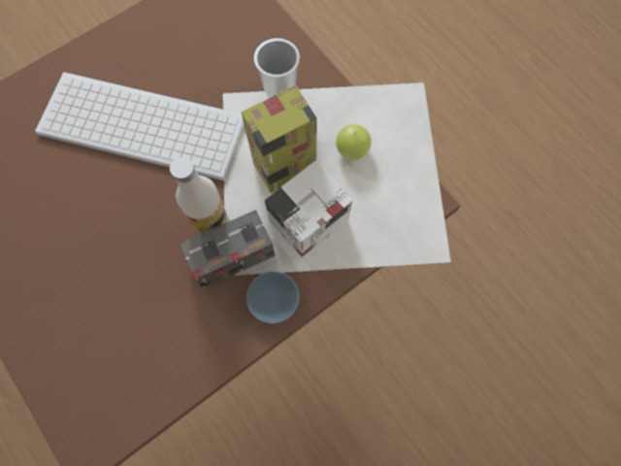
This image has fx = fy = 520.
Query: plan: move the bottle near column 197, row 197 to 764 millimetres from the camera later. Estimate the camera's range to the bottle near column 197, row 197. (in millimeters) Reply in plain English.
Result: The depth of the bottle near column 197, row 197 is 737 millimetres.
